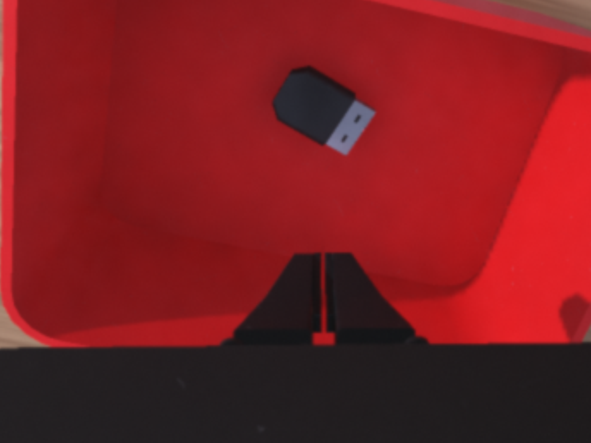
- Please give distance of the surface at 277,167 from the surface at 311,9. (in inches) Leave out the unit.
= 3
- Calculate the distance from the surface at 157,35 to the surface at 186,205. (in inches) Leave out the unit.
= 3.3
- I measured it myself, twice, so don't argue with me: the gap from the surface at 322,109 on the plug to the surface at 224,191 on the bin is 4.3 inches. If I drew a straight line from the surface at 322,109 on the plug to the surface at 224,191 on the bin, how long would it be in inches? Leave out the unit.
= 4.3
